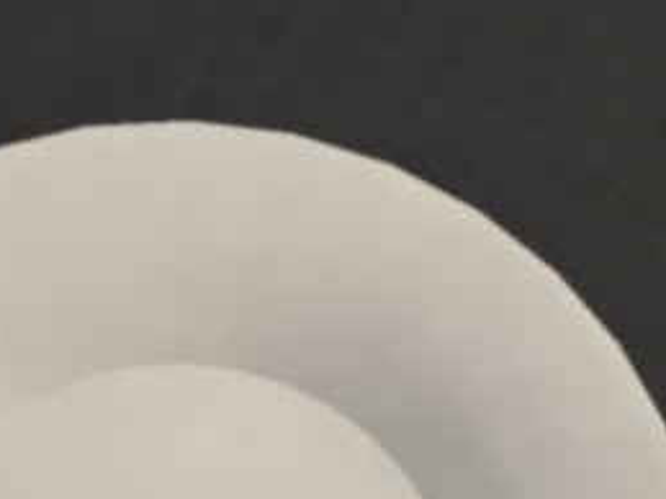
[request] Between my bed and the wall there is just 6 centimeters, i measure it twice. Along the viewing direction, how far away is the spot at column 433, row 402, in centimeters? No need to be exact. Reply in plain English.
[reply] 16 centimeters, roughly.
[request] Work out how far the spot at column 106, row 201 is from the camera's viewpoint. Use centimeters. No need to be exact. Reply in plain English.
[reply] Estimated at 14 centimeters.
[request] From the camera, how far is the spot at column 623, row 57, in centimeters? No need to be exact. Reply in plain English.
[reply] About 17 centimeters.
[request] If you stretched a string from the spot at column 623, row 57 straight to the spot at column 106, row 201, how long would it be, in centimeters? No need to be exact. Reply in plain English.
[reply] approx 9 centimeters
